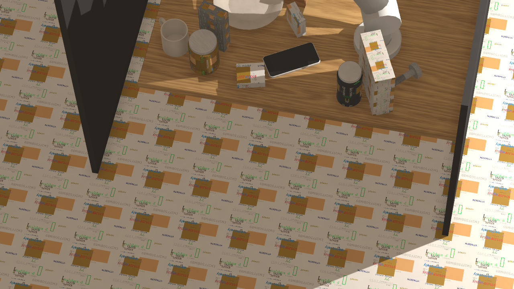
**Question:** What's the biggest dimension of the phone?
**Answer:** 0.16 metres

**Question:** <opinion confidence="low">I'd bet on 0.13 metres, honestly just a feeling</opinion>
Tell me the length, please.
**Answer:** 0.16 metres

